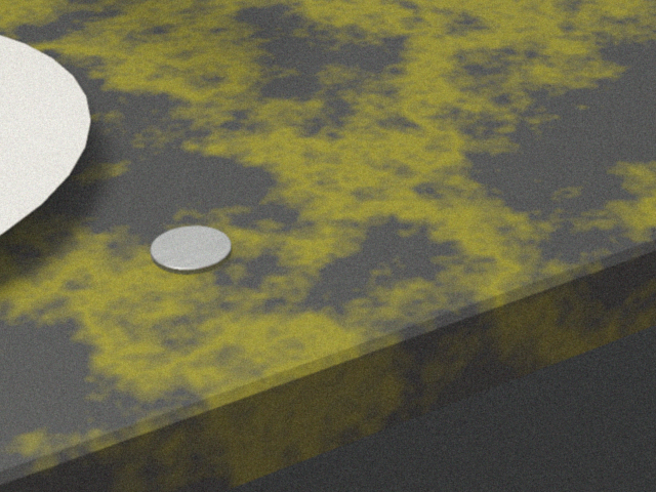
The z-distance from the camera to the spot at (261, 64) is 47.8 centimeters.
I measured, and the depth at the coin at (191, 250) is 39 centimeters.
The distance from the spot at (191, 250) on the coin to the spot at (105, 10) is 18.9 centimeters.
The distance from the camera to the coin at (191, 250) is 39 centimeters.
